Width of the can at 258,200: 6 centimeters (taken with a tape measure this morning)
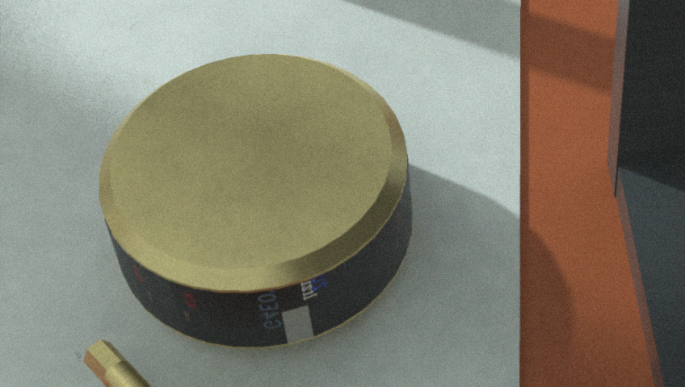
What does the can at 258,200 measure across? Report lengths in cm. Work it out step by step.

True size = 6.0 cm, as given
There's nothing to calculate: the width is 6.0 cm.
